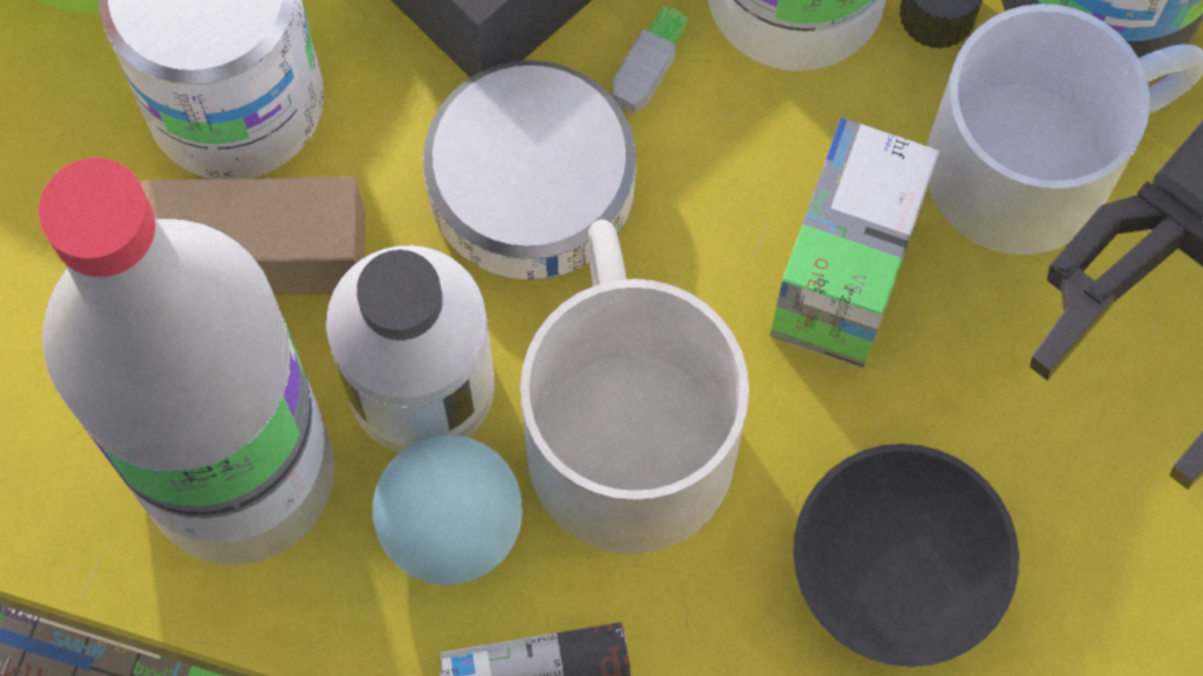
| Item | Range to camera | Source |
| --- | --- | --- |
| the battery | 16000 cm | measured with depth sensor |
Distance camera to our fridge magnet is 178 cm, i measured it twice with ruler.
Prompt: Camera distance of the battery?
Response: About 92.5 cm, going by the photo. Is 16000 cm a typo?

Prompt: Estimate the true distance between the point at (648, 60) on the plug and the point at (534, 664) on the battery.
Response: 25.3 cm.

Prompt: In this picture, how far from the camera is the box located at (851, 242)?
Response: 92.8 cm.

